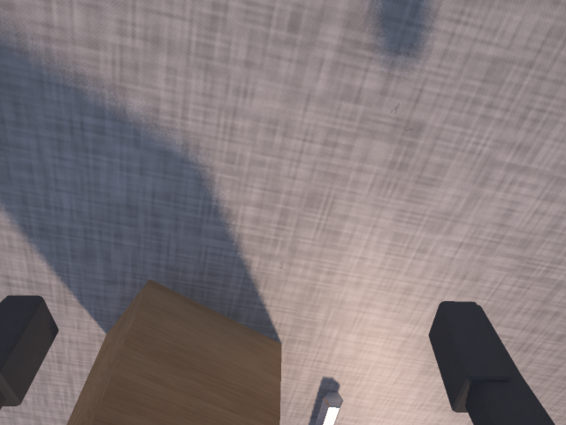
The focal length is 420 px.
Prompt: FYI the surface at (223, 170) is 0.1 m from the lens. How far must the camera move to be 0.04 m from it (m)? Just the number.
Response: 0.06

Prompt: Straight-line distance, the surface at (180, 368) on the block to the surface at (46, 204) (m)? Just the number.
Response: 0.053

